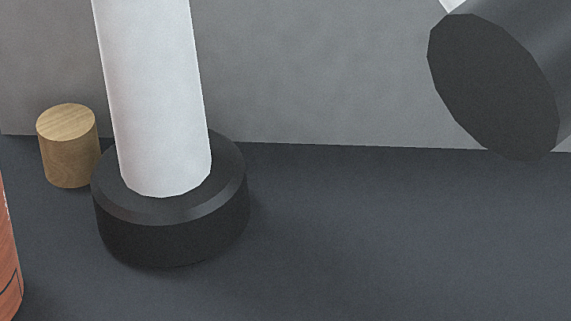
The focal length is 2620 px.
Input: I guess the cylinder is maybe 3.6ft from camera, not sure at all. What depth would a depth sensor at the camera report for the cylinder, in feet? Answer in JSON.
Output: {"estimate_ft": 4.3}
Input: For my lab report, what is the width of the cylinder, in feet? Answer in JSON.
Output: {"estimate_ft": 0.1}
